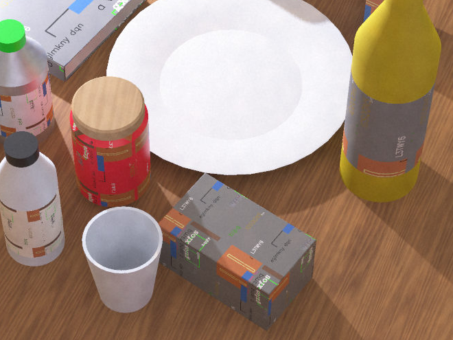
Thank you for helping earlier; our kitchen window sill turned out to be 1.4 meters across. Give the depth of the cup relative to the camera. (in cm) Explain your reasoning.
Physical span ~ 9.7 cm
Edges: (109, 307), (128, 207)
Span in the image = sqrt((128 - 109)**2 + (307 - 207)**2) = 102 px
Focal length ~ 1600 px
Distance from the camera = focal length * physical span / span in the image = 1600 * 9.7 / 102 = 152.2 cm
